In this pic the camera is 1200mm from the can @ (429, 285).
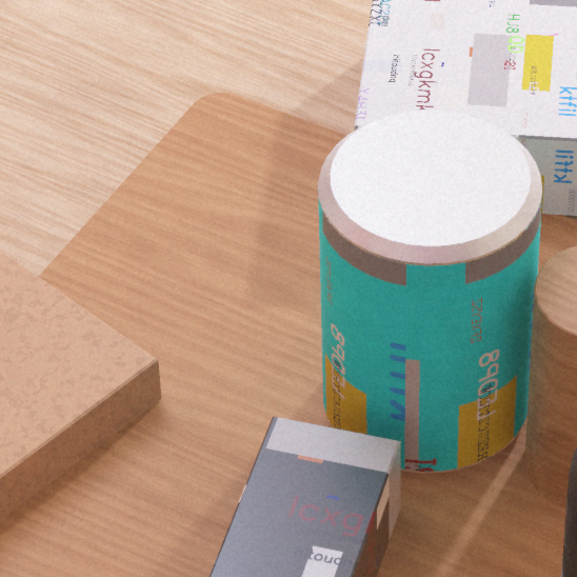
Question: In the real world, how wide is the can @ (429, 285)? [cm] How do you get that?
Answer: Depth: about 120.0 cm (as stated)
Opposite edges: (320, 291), (533, 291)
Size in pixels = 533 - 320 = 213 px
Focal length: about 2830 px
Physical size = depth * size in pixels / focal length = 120.0 * 213 / 2830 = 9.0 cm
